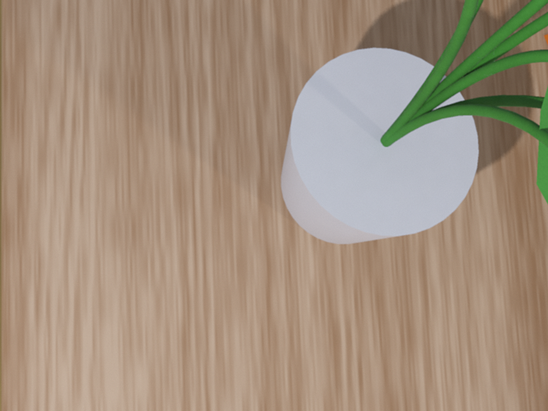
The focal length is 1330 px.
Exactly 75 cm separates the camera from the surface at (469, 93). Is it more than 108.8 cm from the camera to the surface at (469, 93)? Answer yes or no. no
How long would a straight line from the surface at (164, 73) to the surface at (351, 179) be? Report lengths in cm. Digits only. 13.9
